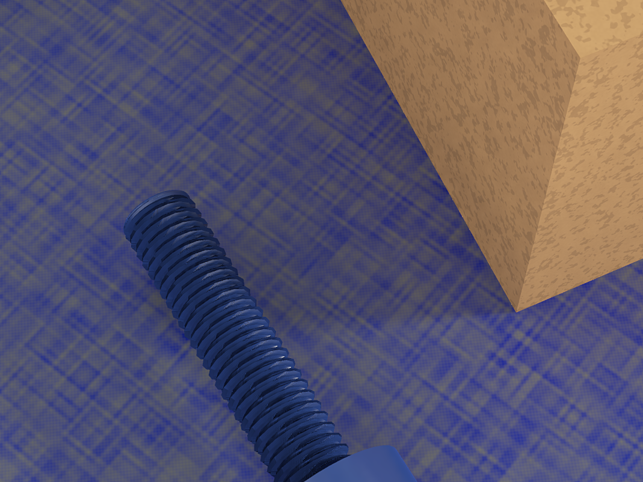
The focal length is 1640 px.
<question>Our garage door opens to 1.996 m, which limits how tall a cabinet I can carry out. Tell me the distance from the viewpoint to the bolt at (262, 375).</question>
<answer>Roughly 0.392 m.</answer>
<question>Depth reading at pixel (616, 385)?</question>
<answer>Roughly 0.419 m.</answer>
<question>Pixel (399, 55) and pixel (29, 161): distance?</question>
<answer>About 0.106 m.</answer>
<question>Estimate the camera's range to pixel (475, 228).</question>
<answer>Somewhere near 0.434 m.</answer>
